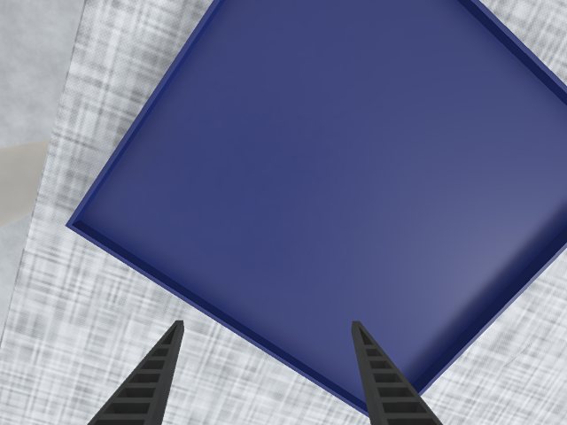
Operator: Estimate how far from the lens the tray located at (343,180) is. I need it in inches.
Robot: 8.9in
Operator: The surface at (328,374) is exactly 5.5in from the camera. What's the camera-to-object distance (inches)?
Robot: 5.5in
